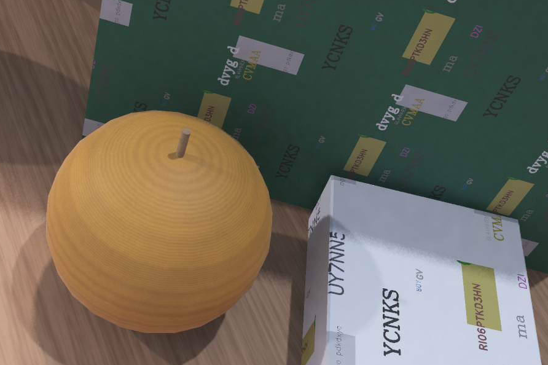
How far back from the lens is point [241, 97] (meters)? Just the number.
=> 0.286
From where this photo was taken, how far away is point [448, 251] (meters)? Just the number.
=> 0.293
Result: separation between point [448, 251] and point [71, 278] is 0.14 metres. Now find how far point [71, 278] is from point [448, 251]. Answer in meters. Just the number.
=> 0.14
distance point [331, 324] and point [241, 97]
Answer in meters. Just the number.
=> 0.089
